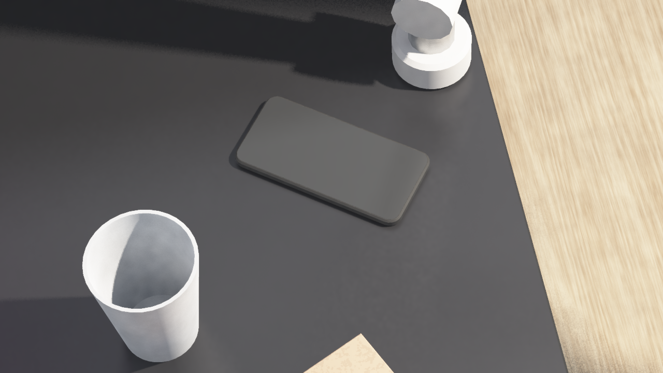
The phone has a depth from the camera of 147 cm.
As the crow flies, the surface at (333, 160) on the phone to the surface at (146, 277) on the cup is 19 cm.
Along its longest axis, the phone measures 15 cm.
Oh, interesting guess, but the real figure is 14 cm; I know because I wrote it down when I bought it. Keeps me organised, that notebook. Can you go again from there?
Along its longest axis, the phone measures 14 cm.
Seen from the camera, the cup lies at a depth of 128 cm.
